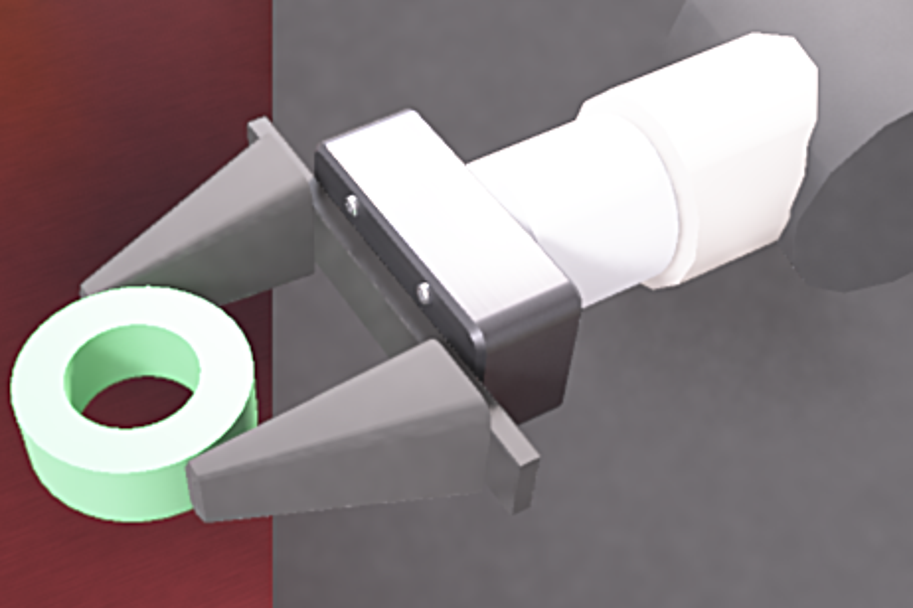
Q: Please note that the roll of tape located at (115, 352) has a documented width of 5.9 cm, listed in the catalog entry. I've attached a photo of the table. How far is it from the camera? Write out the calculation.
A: True size: about 5.9 cm, as given
Edges: (26, 439), (251, 368)
Size in pixels = sqrt((251 - 26)^2 + (439 - 368)^2) = 236 px
Focal length: about 1340 px
Depth = focal length * true size / size in pixels = 1340 * 5.9 / 236 = 33.5 cm
